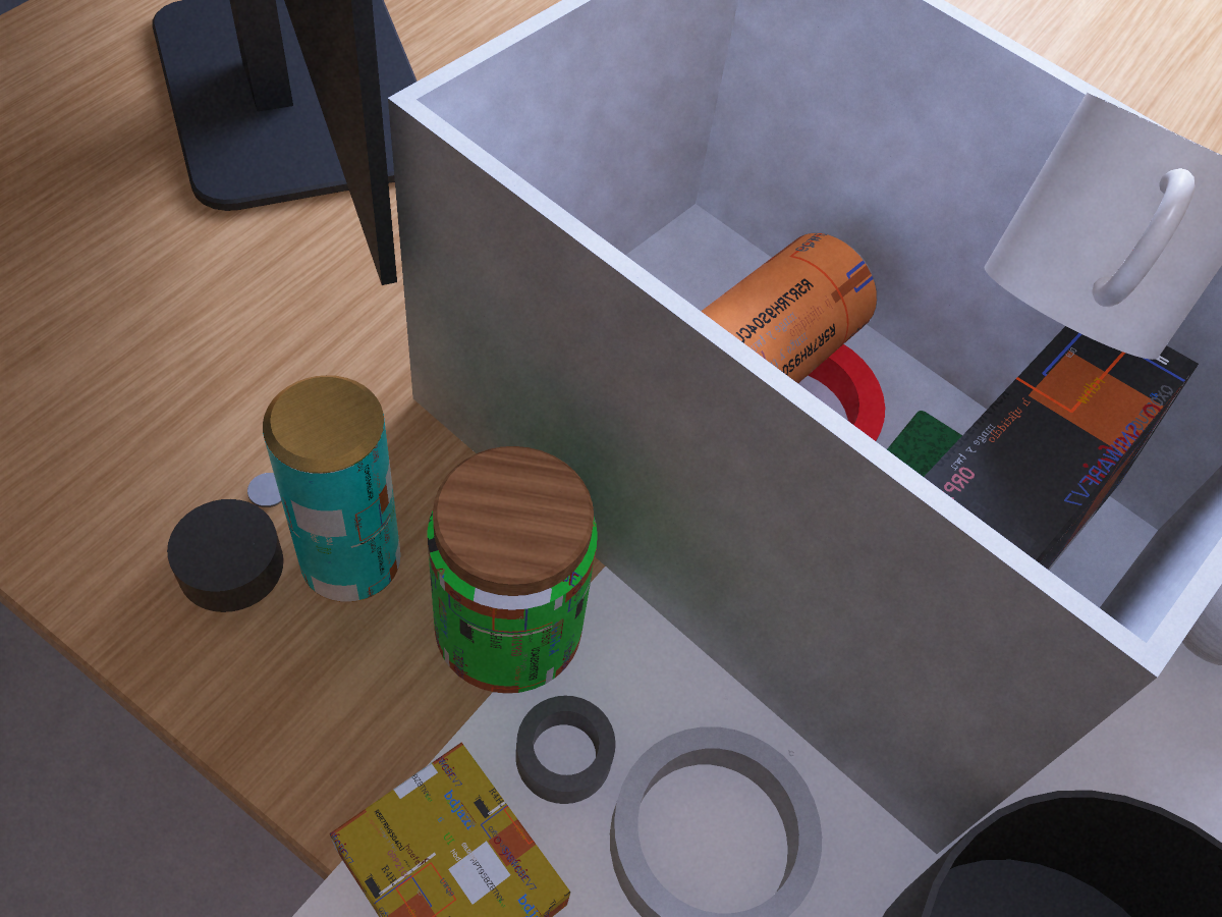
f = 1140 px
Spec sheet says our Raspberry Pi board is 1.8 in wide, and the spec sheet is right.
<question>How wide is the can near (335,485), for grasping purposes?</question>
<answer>Measured across, the can near (335,485) comes to 2 in.</answer>
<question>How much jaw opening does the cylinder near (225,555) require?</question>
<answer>Width-wise, the cylinder near (225,555) comes in at 2.1 in.</answer>
